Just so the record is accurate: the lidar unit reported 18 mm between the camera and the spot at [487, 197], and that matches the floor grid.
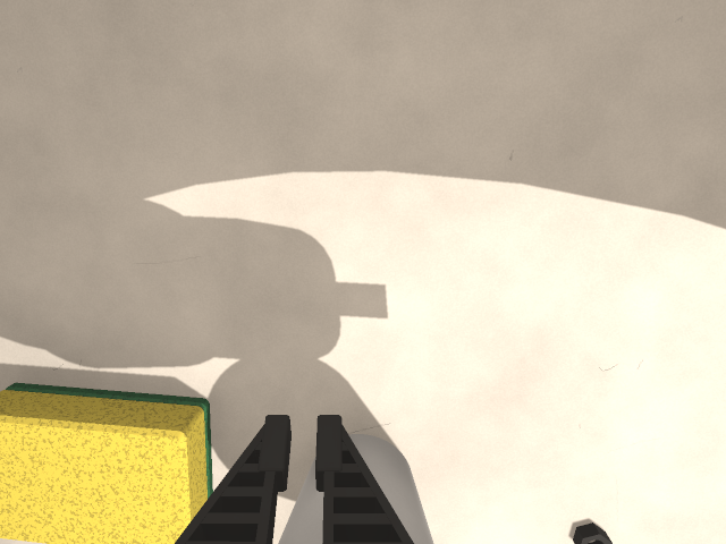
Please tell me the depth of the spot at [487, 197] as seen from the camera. That 18 mm doesn't fit this picture. I'd estimate 17.7 cm.
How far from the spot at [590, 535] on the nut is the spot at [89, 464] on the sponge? 21.9 cm
